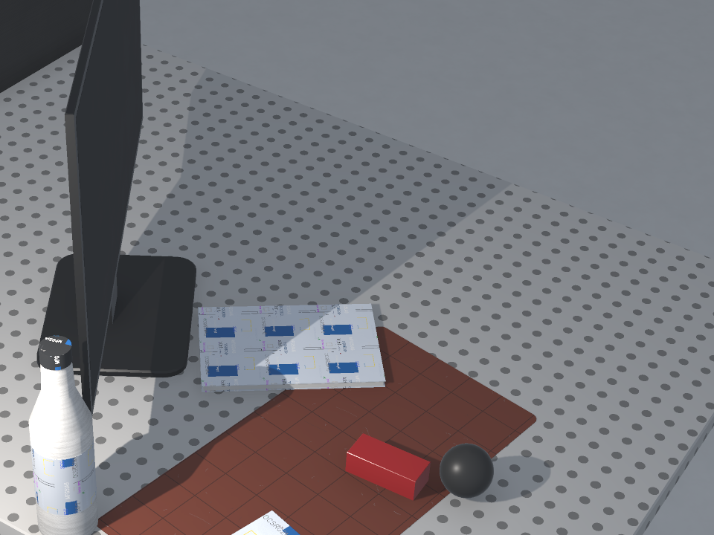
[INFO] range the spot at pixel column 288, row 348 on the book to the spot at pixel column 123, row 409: 0.21 m.
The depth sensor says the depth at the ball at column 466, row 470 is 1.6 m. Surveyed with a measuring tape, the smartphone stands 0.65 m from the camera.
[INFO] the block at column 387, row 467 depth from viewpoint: 1.63 m.
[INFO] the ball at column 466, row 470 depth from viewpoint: 1.6 m.
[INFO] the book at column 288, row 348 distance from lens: 1.8 m.
